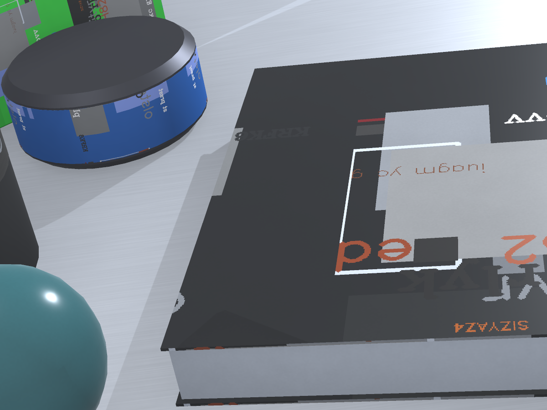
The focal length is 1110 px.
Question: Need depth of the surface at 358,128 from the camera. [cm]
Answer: I'd say 41 cm.

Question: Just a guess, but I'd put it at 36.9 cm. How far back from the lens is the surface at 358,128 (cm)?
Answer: 41 cm, roughly.

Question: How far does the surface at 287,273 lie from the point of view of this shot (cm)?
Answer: Somewhere near 34 cm.

